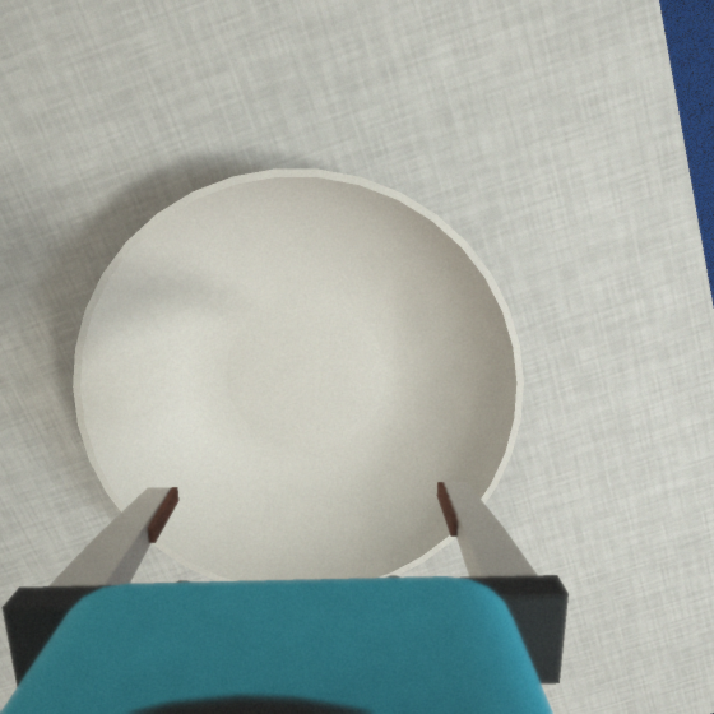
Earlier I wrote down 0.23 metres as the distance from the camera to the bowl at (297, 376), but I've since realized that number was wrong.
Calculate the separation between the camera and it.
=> 0.274 metres.
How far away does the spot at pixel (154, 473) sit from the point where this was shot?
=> 0.26 metres.
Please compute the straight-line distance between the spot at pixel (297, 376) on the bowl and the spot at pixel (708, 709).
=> 0.321 metres.
